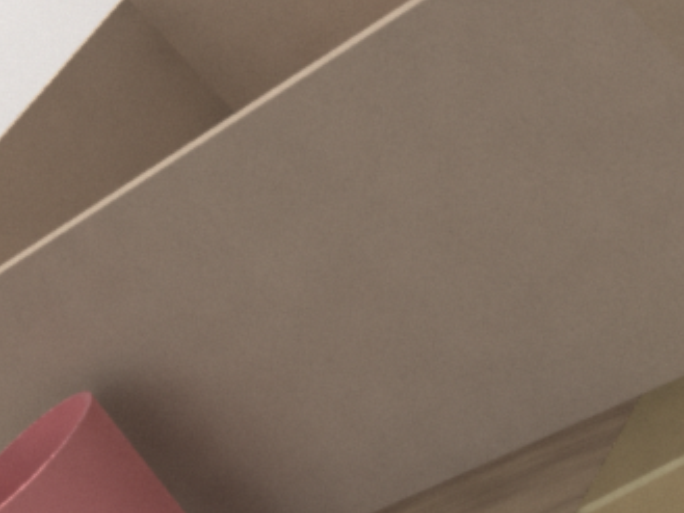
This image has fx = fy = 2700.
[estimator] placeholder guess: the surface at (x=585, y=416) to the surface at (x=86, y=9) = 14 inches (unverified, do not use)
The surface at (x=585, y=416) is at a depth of 40 inches.
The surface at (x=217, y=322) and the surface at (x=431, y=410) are 4 inches apart.
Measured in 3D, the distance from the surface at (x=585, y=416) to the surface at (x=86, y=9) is 152 inches.
